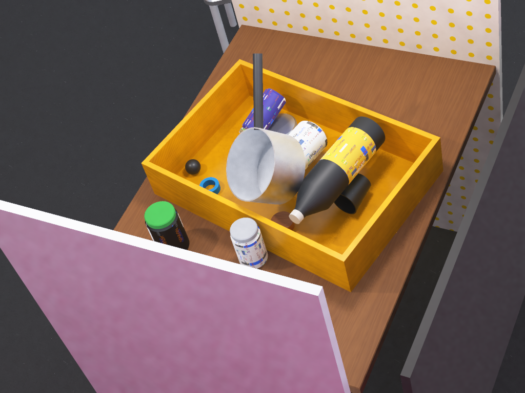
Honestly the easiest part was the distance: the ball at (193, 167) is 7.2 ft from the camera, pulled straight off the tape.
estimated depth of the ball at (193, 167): 7.2 ft
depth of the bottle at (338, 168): 6.5 ft
